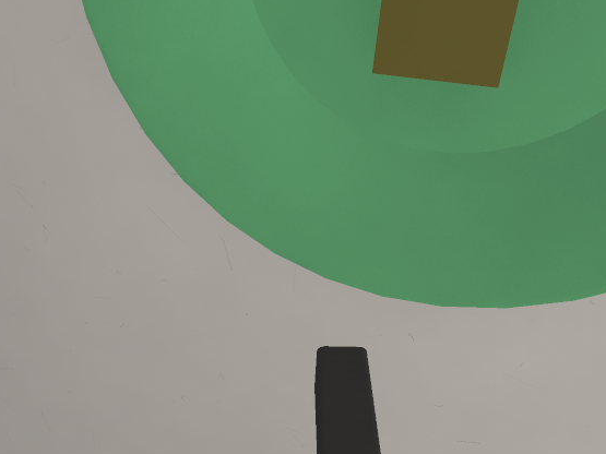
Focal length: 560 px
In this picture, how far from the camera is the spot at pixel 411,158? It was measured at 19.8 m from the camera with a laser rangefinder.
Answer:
Roughly 19.8 centimetres. The 19.8 m figure must have the wrong number or unit.
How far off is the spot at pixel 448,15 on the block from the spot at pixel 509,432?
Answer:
About 18.3 centimetres.
